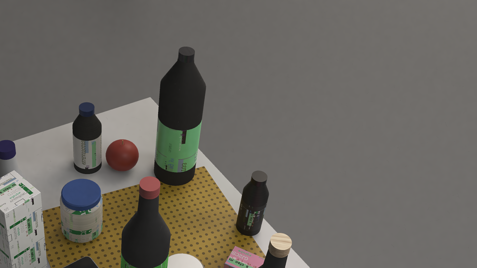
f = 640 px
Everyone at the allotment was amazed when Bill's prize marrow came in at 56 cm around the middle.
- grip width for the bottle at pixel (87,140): 6 cm
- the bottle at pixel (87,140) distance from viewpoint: 128 cm
